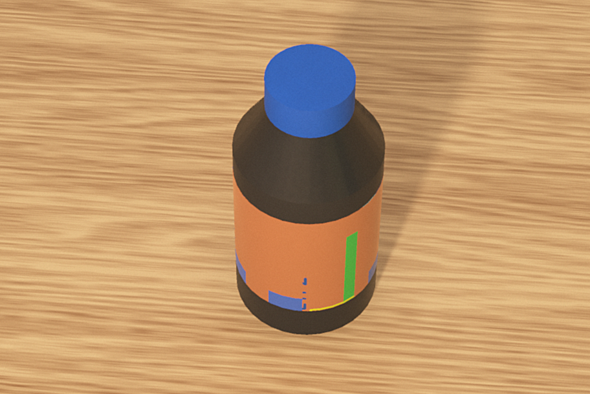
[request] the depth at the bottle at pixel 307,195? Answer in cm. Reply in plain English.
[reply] 56.8 centimetres, roughly.
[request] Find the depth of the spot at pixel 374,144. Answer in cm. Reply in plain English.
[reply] 57.8 centimetres, roughly.
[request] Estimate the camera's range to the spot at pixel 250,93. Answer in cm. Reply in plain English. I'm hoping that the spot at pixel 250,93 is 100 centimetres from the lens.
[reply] The camera is 70.3 centimetres from the spot at pixel 250,93.
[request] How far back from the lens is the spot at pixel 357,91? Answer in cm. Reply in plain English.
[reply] The camera is 70.4 centimetres from the spot at pixel 357,91.
